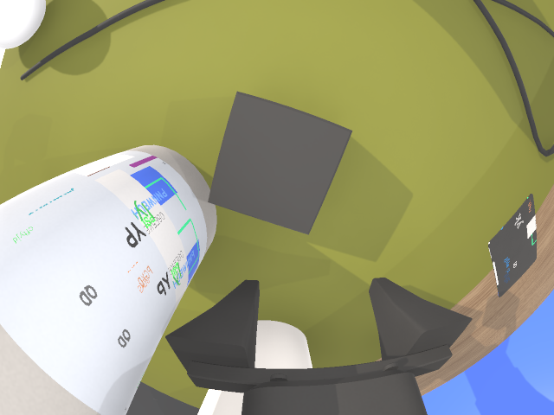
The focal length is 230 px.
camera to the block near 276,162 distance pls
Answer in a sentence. The camera sees the block near 276,162 at a depth of 7 cm.
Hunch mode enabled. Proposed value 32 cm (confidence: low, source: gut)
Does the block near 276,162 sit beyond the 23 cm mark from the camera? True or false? False
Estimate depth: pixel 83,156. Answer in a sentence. Pixel 83,156 has a depth from the camera of 10 cm.
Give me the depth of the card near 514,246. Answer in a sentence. The card near 514,246 is at a depth of 10 cm.
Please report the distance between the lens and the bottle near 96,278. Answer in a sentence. The z-distance from the camera to the bottle near 96,278 is 3 cm.
